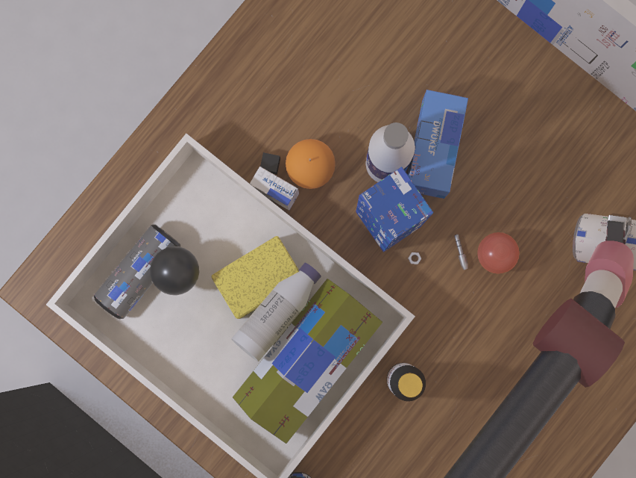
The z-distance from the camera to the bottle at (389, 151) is 52 in.
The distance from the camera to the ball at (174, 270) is 55 in.
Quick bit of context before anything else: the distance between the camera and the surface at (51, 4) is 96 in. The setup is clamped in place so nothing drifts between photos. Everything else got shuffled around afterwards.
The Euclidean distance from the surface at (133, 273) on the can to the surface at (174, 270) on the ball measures 3 in.
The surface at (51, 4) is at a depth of 96 in.
